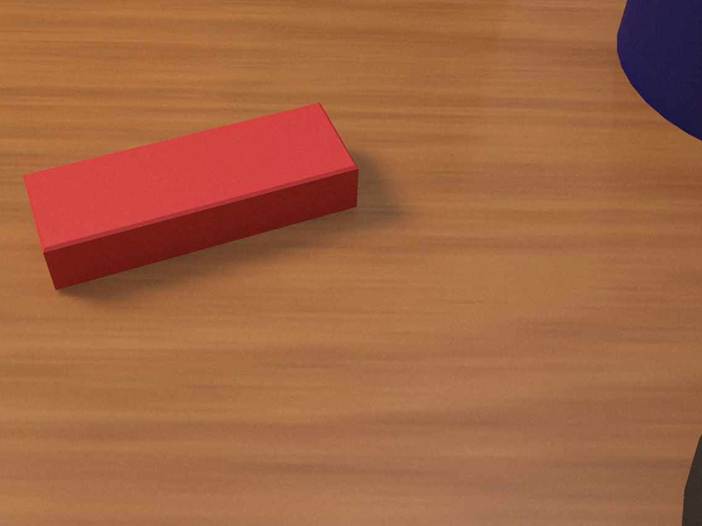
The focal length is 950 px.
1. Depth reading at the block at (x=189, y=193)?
24.4 centimeters
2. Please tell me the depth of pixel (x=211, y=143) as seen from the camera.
25.6 centimeters
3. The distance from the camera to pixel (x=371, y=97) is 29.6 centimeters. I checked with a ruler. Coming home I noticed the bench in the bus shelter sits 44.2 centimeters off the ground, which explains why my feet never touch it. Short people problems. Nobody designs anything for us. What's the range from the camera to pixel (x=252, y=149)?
25.5 centimeters
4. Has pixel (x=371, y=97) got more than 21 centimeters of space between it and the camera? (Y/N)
Y
